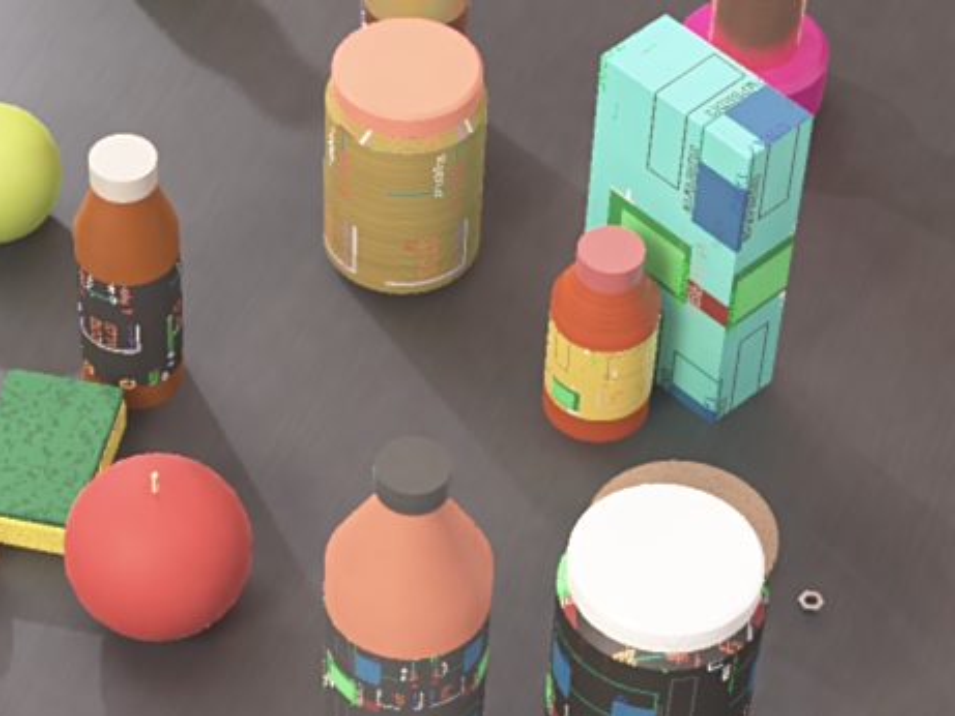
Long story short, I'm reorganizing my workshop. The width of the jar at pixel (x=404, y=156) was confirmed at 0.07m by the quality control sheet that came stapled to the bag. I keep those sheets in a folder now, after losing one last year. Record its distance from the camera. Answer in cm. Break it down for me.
Actual span ≈ 7.0 cm (your figure)
Endpoints: (327, 154), (484, 157)
Apparent span = sqrt((484 - 327)^2 + (157 - 154)^2) = 157 px
Focal length ≈ 3410 px
Distance = focal length * actual span / apparent span = 3410 * 7.0 / 157 = 152.0 cm
